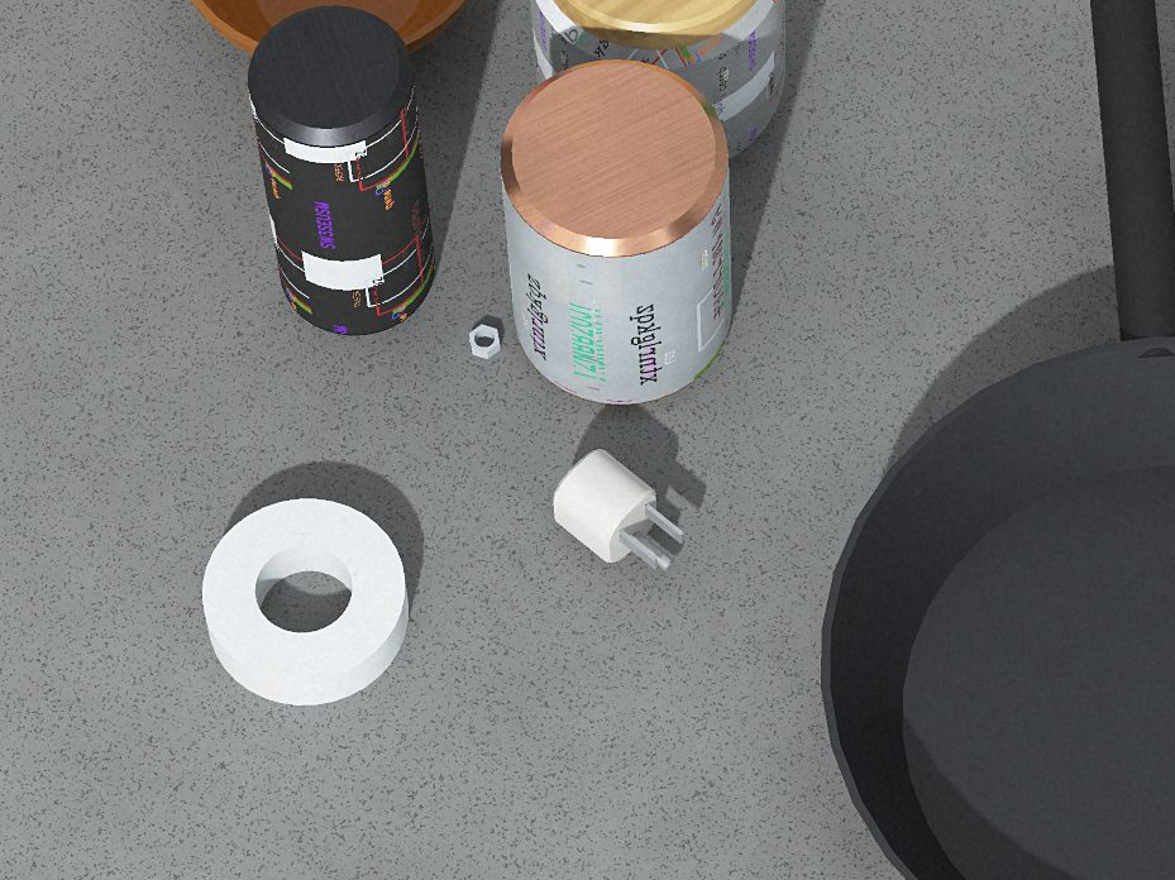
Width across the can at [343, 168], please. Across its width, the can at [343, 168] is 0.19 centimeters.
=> It looks closer to 5 centimeters, so I'd double-check that 0.19 centimeters.
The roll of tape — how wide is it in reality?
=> 7 centimeters
